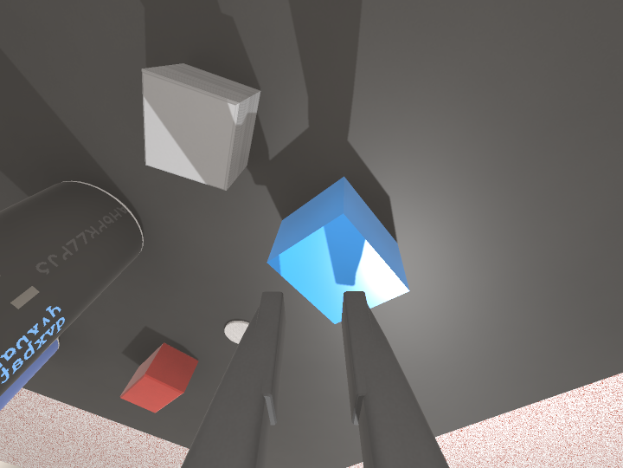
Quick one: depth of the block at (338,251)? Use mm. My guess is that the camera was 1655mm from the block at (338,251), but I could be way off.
112
